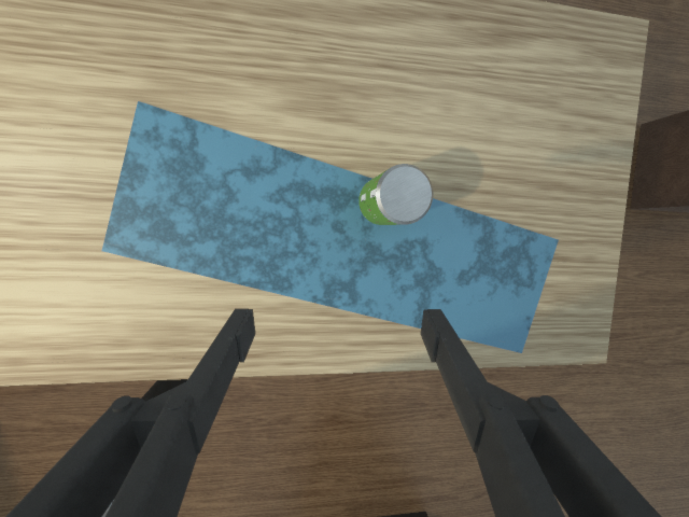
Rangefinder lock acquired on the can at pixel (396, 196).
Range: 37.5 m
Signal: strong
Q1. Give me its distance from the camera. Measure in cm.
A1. That 37.5 m doesn't fit this picture. I'd estimate 37.5cm.

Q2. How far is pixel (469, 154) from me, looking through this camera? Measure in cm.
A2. approx. 50.3cm

